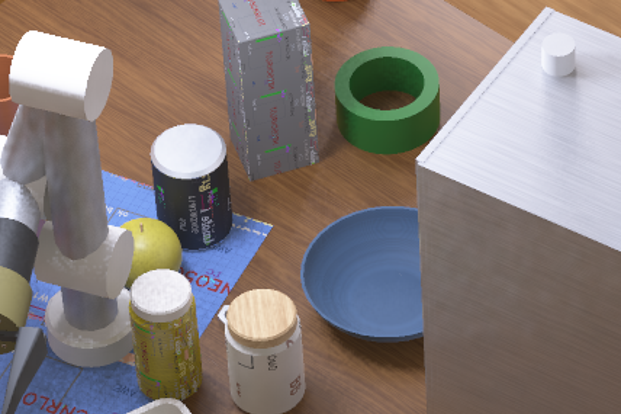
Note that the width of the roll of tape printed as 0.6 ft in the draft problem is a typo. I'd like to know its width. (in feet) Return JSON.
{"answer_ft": 0.3}
